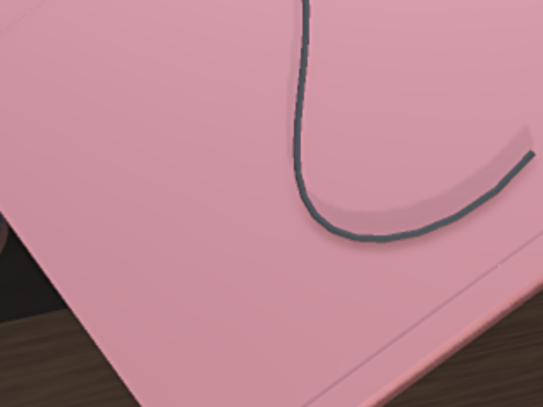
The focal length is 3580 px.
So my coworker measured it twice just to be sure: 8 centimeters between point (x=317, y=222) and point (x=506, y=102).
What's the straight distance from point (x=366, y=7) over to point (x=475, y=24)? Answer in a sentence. I get 4 centimeters.
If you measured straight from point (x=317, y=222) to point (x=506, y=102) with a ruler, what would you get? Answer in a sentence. It comes to 8 centimeters.
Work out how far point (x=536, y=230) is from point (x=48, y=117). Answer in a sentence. It comes to 18 centimeters.
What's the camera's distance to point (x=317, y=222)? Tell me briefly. 128 centimeters from the camera.
